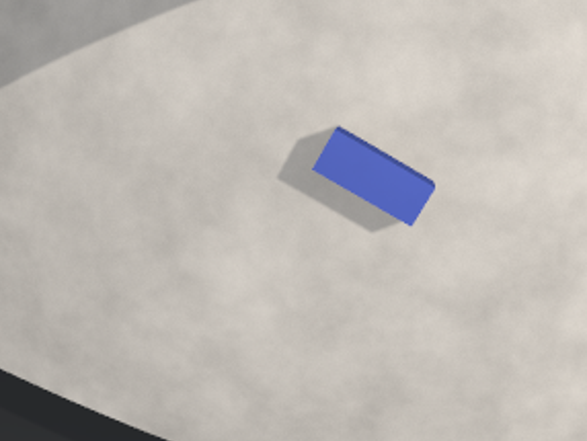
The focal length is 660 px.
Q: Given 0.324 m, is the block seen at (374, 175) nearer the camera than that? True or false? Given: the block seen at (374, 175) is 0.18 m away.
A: true
